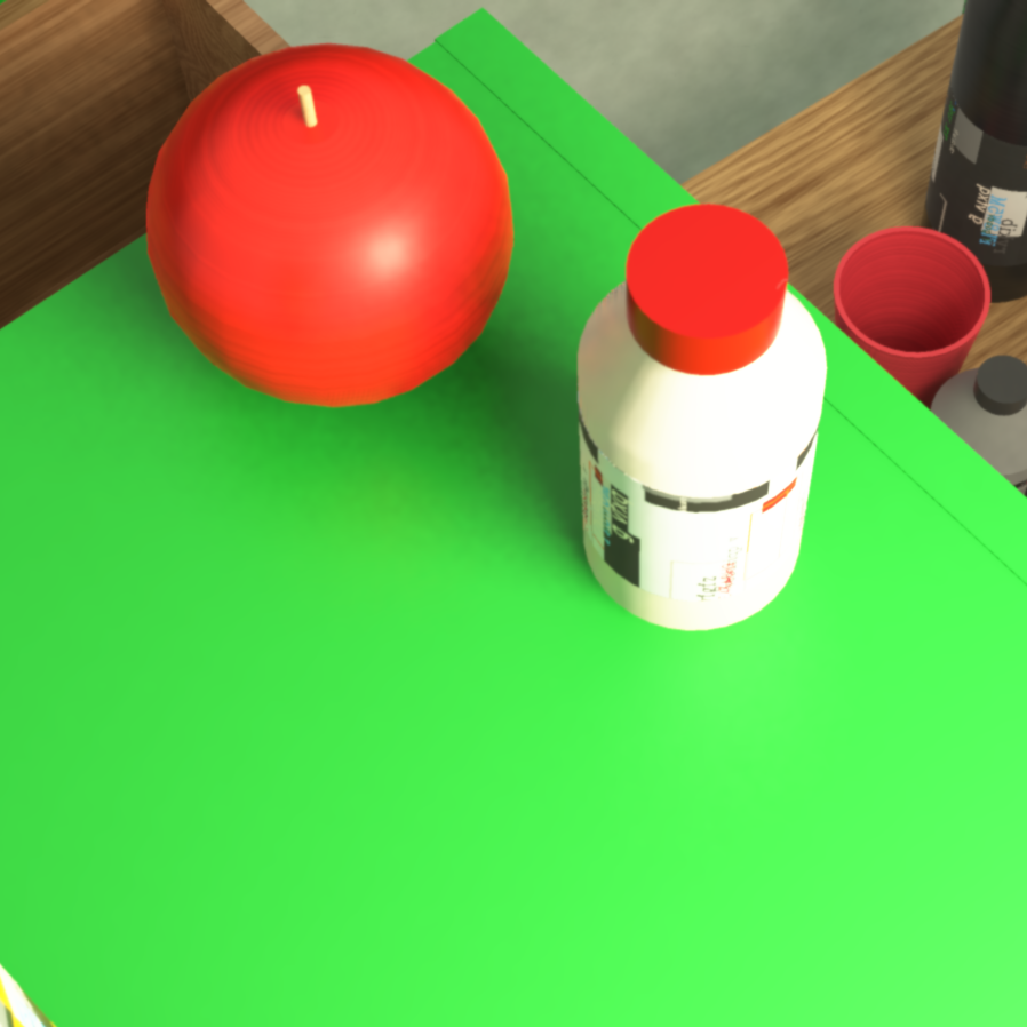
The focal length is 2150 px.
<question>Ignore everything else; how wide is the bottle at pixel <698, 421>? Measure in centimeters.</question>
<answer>Around 4.7 centimetres</answer>
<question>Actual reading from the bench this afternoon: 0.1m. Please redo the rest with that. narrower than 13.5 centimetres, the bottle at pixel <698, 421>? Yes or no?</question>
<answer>Yes</answer>
